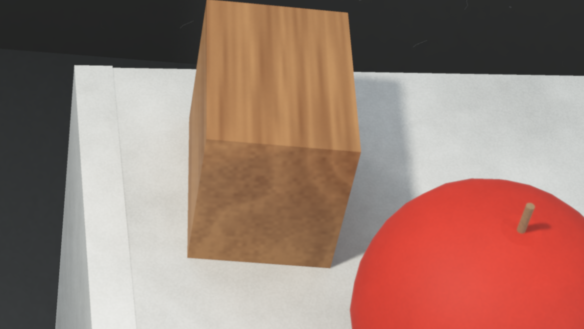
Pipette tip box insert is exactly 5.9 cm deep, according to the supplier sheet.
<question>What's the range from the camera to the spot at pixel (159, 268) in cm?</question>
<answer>Roughly 50.9 cm</answer>
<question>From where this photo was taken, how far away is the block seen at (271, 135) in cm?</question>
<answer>Roughly 48 cm</answer>
